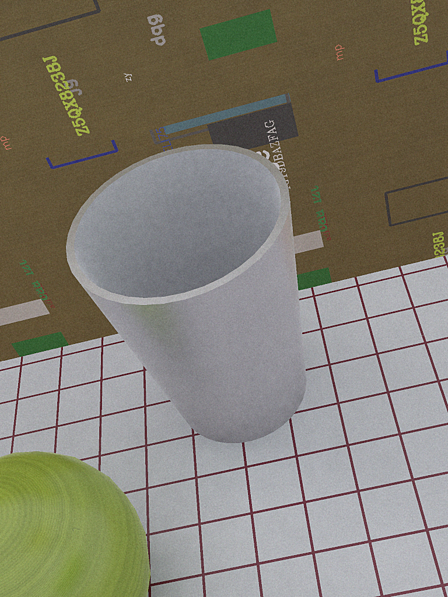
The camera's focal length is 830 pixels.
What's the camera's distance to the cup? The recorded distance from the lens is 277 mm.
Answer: 277 mm
